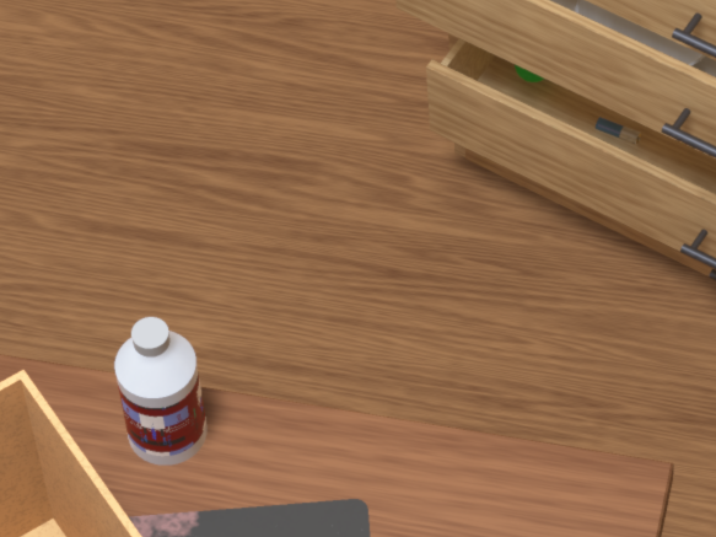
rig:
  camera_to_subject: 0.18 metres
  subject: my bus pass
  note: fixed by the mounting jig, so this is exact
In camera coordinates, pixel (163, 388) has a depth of 3.16 metres.
